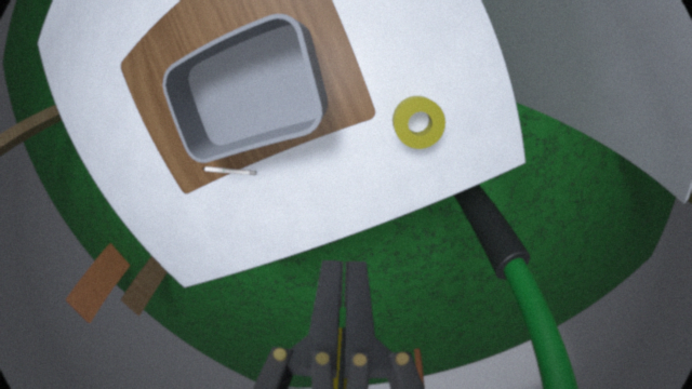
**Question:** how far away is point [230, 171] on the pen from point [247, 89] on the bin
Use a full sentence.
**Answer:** Between point [247, 89] on the bin and point [230, 171] on the pen, the distance is 13.2 centimetres.

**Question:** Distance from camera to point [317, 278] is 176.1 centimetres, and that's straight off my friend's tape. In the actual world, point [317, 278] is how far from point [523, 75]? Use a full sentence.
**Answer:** Measured in 3D, the distance from point [317, 278] to point [523, 75] is 175.6 centimetres.

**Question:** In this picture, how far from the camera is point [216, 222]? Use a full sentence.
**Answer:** Relative to the camera, point [216, 222] sits at a depth of 41.6 centimetres.

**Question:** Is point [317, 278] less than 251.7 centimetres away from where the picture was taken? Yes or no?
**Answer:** yes

